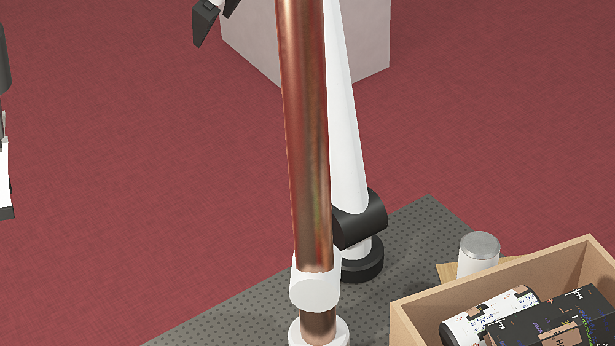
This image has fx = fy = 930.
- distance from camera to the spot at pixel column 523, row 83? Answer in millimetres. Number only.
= 3181
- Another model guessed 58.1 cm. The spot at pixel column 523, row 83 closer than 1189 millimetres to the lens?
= No.
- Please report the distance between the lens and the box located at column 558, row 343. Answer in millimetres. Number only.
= 1067
